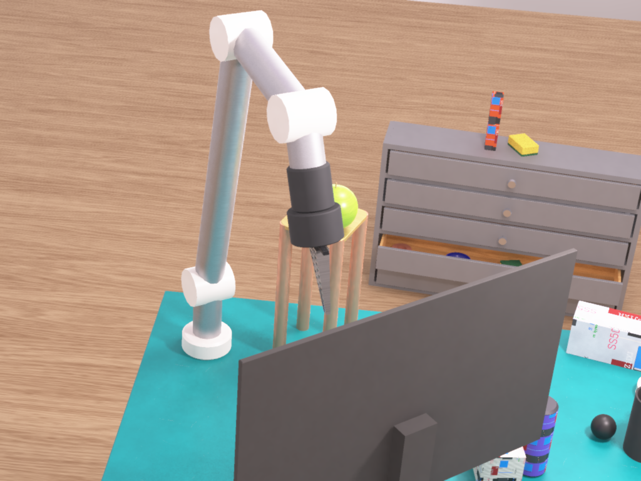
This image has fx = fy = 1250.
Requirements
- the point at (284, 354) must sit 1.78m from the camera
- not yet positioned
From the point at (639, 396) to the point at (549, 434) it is 0.2m.
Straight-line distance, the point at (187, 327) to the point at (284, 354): 0.8m.
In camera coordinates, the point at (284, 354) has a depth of 1.48m.
